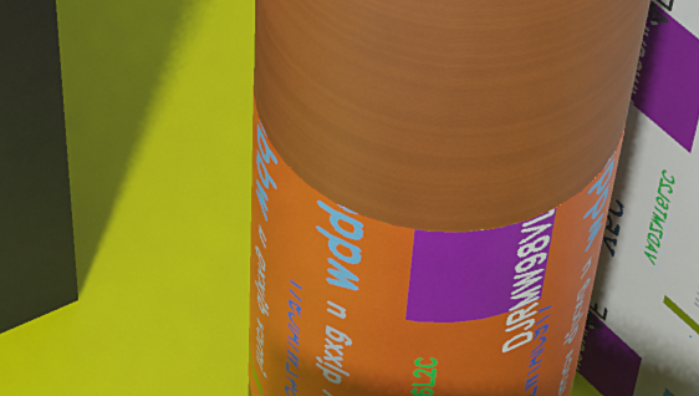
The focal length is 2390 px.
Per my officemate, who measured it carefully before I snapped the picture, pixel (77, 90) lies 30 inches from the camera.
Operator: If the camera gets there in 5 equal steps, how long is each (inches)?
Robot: 6 inches
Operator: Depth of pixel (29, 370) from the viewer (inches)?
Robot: 27.3 inches
